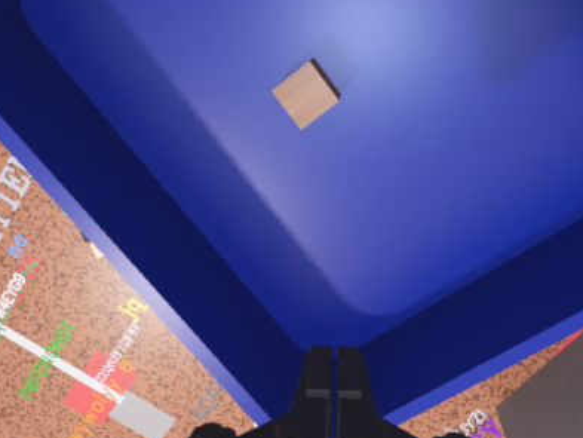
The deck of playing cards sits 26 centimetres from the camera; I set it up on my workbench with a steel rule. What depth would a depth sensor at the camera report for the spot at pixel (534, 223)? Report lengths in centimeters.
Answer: 24.2 centimetres.
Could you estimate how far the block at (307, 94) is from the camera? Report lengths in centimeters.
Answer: 21.7 centimetres.
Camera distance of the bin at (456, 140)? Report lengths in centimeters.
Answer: 23.5 centimetres.
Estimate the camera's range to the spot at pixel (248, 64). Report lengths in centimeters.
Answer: 23.5 centimetres.
